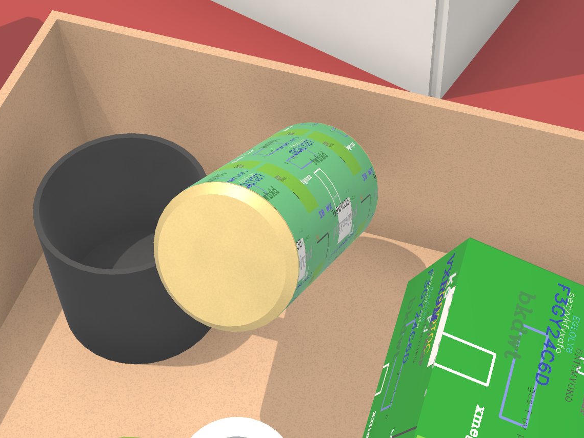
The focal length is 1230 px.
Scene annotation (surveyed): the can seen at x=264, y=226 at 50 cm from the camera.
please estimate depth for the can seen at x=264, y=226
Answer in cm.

50 cm.

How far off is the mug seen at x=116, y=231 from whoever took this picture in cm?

69 cm.

